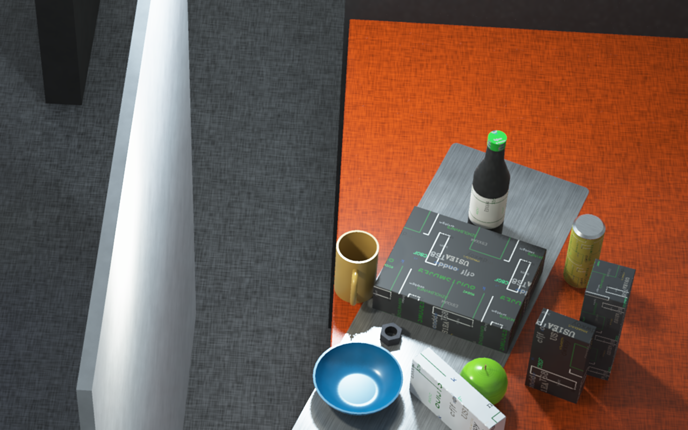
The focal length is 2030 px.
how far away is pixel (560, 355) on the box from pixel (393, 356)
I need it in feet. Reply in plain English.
Around 0.9 feet.
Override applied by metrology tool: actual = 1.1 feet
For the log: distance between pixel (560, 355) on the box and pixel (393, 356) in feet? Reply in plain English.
Based on your figure, 1.1 feet.
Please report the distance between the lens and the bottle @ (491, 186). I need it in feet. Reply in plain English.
Depth: 13.7 feet.
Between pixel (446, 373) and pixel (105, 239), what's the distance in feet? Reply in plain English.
2.6 feet
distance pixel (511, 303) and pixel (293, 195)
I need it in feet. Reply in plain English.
6.3 feet
